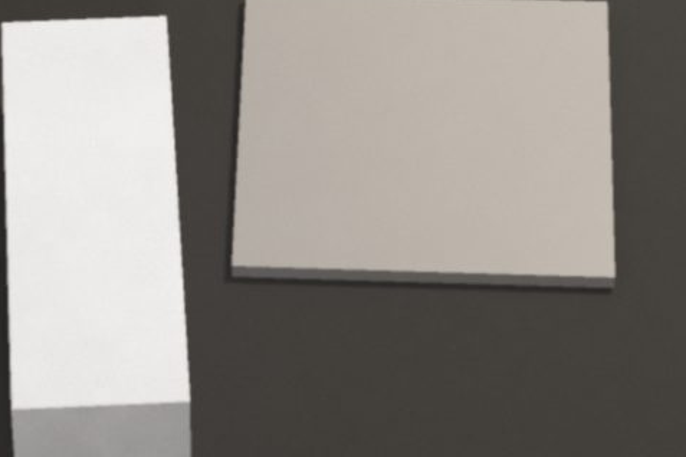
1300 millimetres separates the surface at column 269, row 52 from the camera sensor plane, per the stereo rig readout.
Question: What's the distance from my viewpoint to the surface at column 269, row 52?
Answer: 1300 millimetres.

